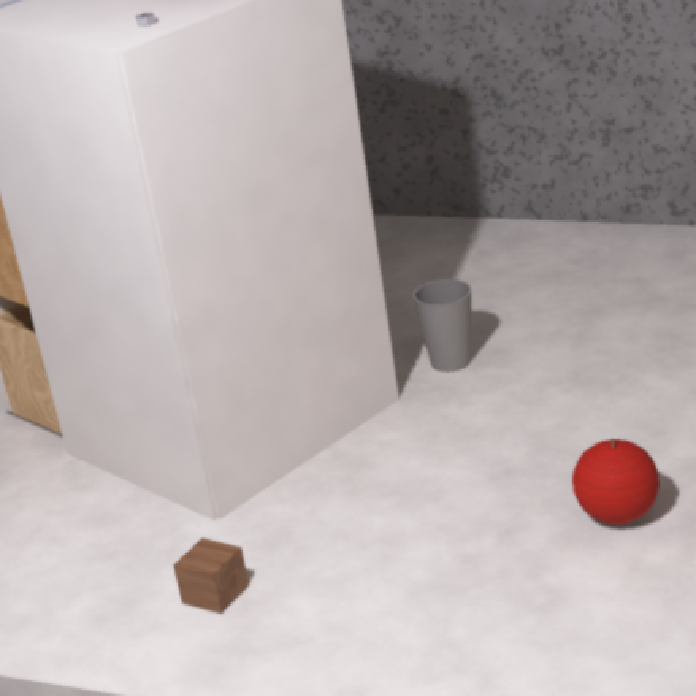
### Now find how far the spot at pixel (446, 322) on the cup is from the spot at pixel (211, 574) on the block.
47cm.

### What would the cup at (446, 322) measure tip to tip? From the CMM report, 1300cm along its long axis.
That 1300cm doesn't fit this picture. I'd estimate 11cm.

